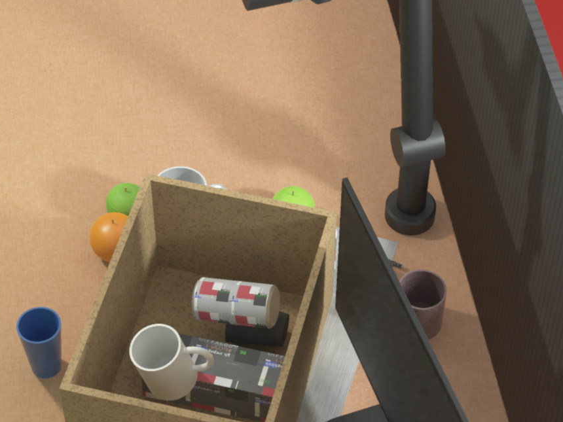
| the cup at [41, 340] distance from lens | 2.56 m |
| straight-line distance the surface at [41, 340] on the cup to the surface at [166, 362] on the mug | 0.22 m |
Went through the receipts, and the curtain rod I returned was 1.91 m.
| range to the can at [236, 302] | 2.48 m |
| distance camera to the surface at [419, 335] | 2.14 m |
